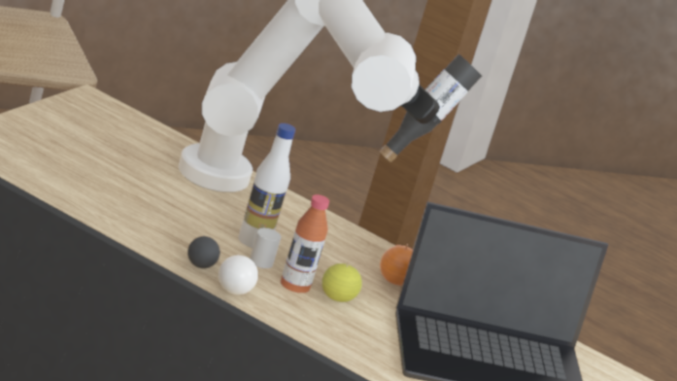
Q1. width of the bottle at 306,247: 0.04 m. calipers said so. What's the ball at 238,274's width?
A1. 0.05 m.

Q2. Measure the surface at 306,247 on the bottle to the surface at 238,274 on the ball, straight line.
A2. 0.1 m.

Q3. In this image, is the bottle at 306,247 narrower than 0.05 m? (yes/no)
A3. Yes.

